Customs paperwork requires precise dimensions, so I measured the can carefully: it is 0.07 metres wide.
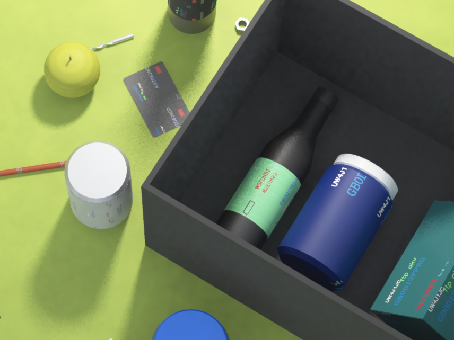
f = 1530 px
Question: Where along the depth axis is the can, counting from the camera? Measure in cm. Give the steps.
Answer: True size ≈ 7.0 cm (as stated)
Endpoints: (68, 191), (131, 178)
Apparent size = √((131 - 68)² + (191 - 178)²) = 64 px
Depth = focal length · true size / apparent size = 1530 · 7.0 / 64 = 167.3 cm
